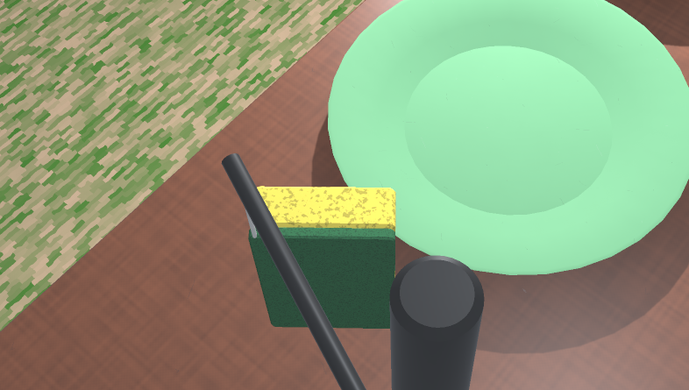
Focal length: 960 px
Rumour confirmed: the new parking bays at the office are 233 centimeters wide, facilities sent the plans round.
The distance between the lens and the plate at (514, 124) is 69.6 centimeters.
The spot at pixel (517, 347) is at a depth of 61.2 centimeters.
